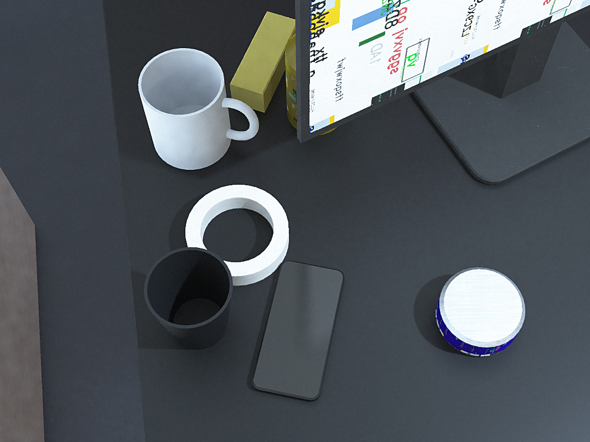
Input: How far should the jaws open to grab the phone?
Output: 7 cm.
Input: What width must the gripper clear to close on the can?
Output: 8 cm.
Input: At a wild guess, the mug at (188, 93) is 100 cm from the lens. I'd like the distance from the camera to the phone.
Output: 87 cm.
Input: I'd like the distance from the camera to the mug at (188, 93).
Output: 98 cm.
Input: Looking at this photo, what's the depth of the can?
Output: 85 cm.
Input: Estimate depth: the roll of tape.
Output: 93 cm.
